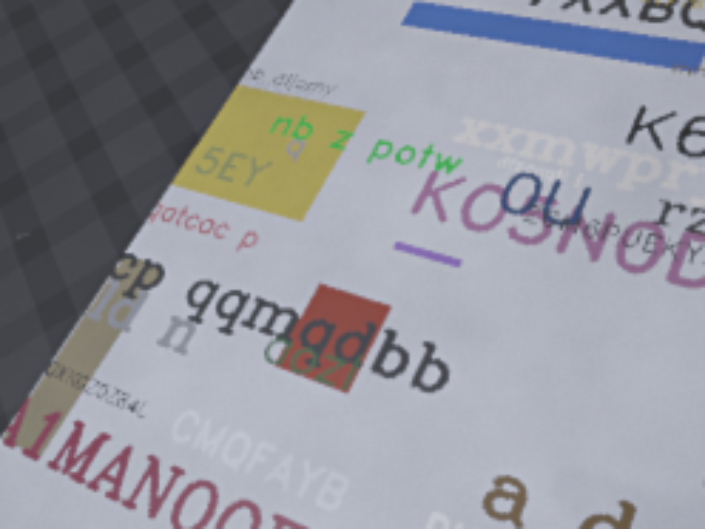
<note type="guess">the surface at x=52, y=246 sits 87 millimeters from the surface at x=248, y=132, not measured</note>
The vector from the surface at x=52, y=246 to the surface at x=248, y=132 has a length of 72 millimeters.
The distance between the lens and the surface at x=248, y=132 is 245 millimeters.
